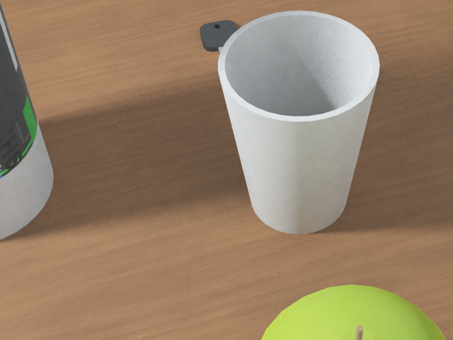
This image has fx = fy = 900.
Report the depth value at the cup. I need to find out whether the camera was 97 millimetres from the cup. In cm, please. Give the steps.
True size ≈ 10.6 cm
Endpoints: (285, 11), (337, 218)
Apparent size = √((337 - 285)² + (218 - 11)²) = 213 px
Distance from the camera = focal length × true size / apparent size = 900 × 10.6 / 213 = 44.8 cm
